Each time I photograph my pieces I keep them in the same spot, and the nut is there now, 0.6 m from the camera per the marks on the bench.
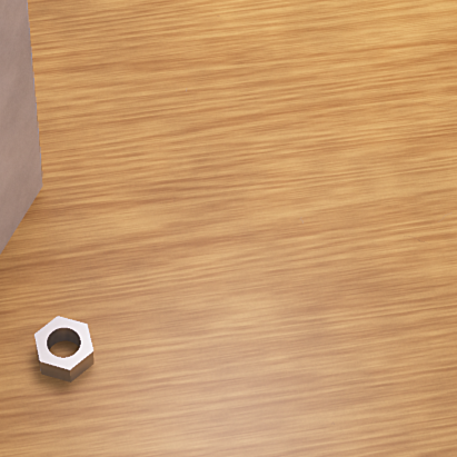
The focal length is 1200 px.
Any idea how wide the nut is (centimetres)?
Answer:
2.7 centimeters
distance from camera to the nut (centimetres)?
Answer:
No need to estimate: it's 60 centimeters.
